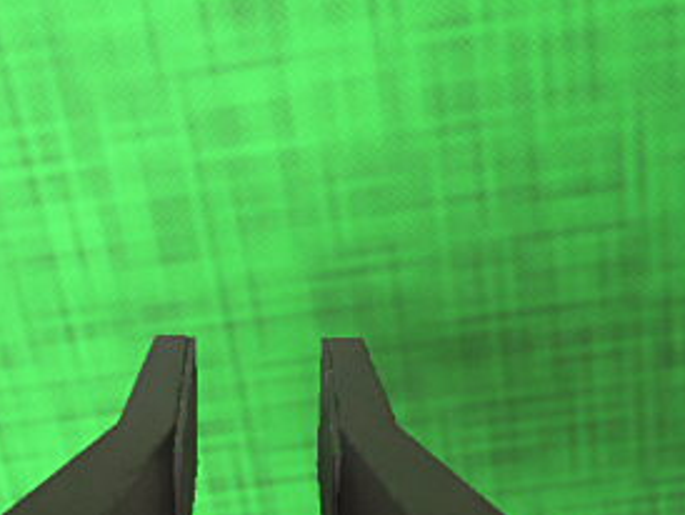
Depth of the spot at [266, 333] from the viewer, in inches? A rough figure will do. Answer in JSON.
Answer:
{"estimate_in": 6}
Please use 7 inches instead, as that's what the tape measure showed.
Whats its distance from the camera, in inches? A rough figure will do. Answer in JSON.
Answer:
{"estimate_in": 7}
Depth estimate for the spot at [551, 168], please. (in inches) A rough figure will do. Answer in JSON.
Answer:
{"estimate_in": 7}
